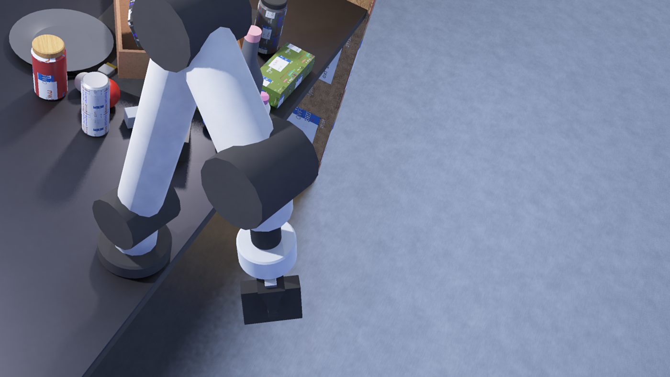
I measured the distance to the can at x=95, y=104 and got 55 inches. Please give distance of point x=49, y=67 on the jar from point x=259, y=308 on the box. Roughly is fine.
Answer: Straight line: 28 inches.
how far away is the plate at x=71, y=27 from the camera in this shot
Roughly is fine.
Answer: 65 inches.
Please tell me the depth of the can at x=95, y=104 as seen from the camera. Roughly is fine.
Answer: 55 inches.
